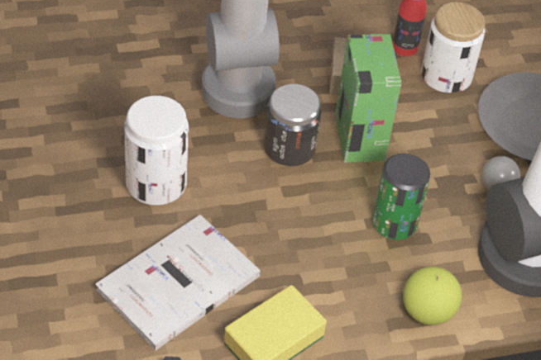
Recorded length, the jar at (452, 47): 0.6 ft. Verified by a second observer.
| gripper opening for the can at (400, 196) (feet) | 0.3 |
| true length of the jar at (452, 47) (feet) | 0.6 |
